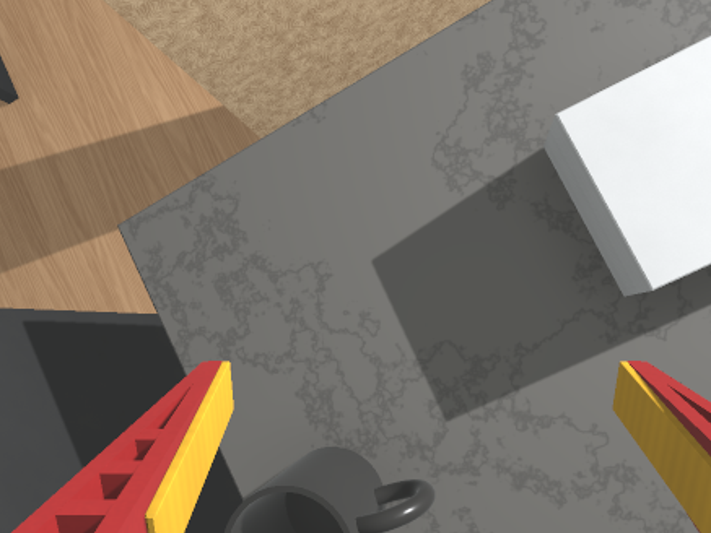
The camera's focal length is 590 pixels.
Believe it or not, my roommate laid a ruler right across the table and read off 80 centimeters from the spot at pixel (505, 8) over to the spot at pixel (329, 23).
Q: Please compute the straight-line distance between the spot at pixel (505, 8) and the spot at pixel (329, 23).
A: 80 centimeters.
